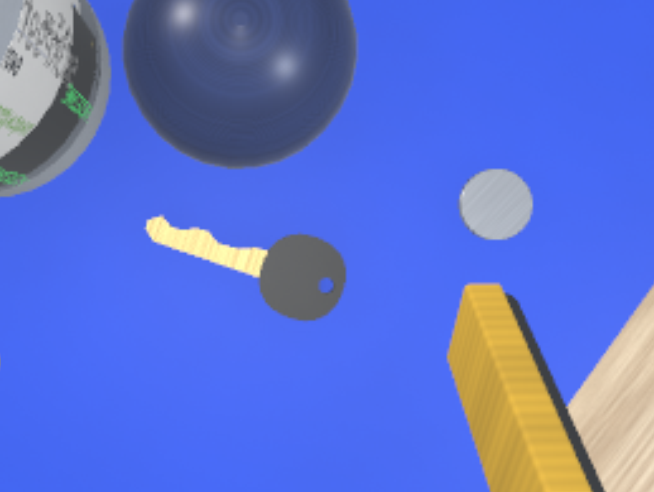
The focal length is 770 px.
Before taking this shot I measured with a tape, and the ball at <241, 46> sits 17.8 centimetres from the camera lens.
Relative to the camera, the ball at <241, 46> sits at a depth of 17.8 centimetres.
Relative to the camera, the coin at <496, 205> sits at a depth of 24.8 centimetres.
